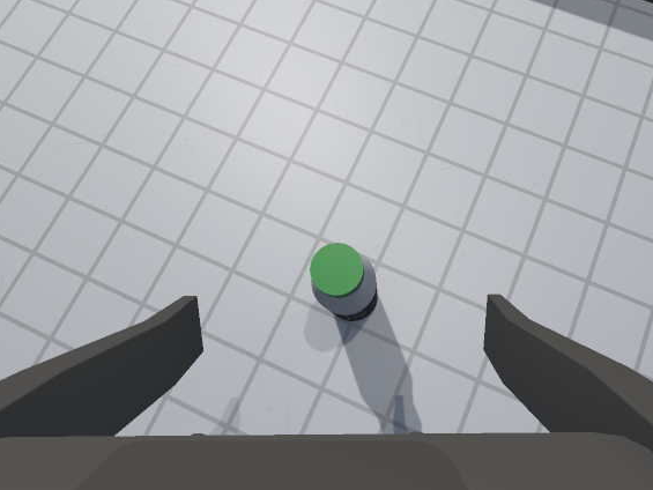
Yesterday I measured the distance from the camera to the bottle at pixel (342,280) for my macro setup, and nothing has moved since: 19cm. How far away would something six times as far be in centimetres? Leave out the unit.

114

